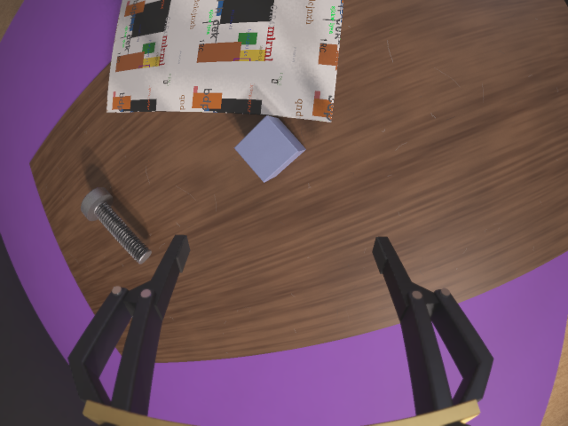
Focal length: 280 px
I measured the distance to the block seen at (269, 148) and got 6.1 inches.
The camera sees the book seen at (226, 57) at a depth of 6.3 inches.
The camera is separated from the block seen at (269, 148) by 6.1 inches.
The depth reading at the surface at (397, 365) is 8.1 inches.
